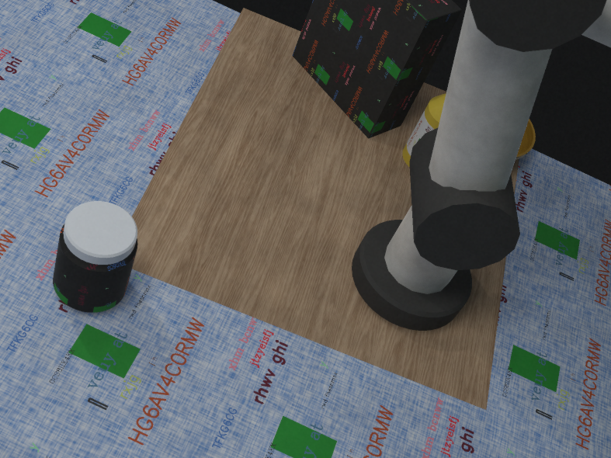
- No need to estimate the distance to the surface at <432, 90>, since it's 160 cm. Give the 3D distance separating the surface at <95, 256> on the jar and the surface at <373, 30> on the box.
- 58.3 cm
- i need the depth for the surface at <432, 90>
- 160 cm
